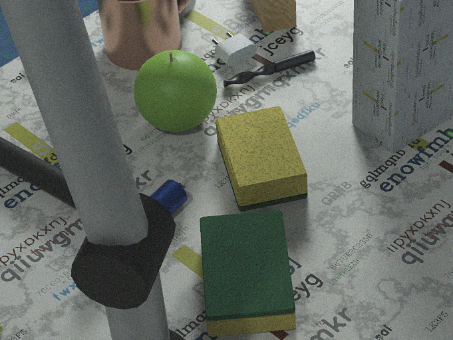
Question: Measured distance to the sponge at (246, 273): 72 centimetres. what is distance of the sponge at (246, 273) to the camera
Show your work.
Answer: Distance = 72.0 cm, as given
No estimate is needed, so the answer is 72.0 cm.
